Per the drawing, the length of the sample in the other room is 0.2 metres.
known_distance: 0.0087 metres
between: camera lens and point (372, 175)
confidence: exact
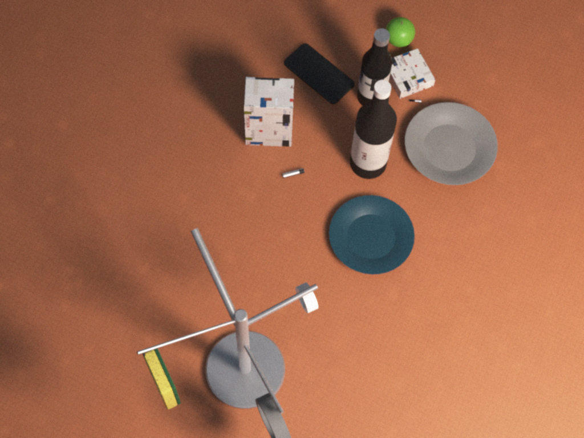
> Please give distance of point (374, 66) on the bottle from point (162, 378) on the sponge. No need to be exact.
0.8 metres
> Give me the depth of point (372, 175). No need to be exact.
It looks closer to 2.1 metres, so I'd double-check that 0.0087 metres.
